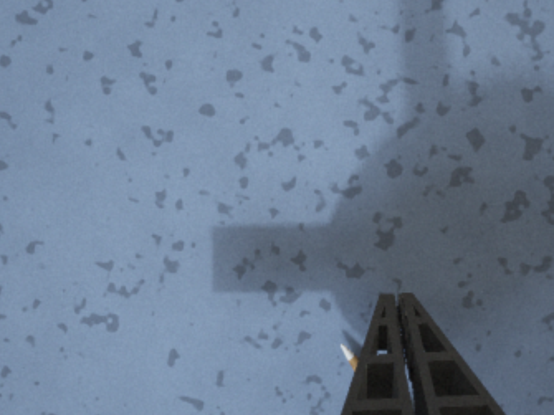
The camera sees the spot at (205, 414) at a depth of 7.1 in.
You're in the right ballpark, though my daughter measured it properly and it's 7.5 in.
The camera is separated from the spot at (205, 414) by 7.5 in.
